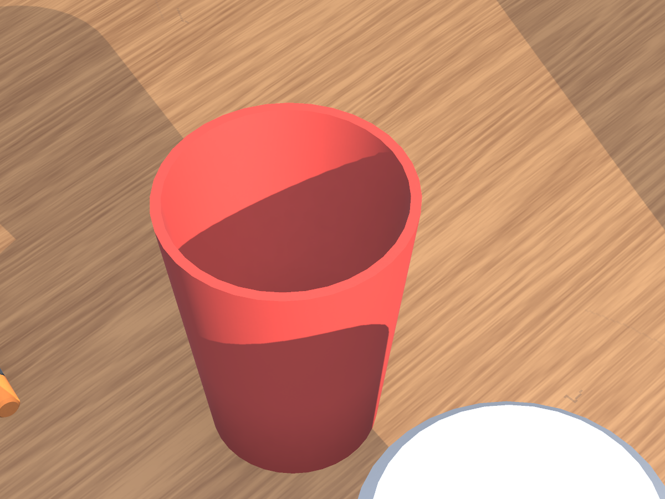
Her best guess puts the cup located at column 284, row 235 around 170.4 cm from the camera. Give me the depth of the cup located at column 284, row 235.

51.9 cm

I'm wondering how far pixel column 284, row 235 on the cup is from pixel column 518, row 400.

9.2 cm

